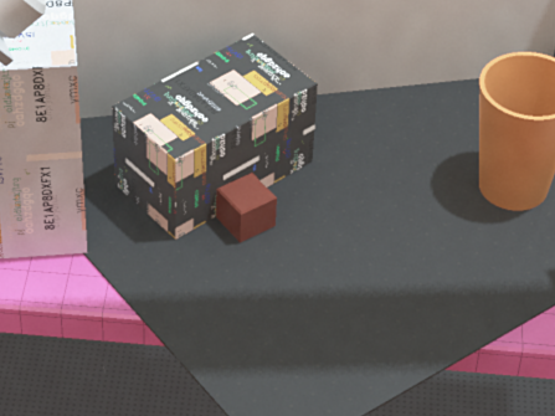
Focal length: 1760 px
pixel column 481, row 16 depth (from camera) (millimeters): 1277
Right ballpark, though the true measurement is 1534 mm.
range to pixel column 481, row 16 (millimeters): 1534
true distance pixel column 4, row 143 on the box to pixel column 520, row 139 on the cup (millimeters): 407
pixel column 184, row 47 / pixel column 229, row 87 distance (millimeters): 86
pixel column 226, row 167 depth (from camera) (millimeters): 1418
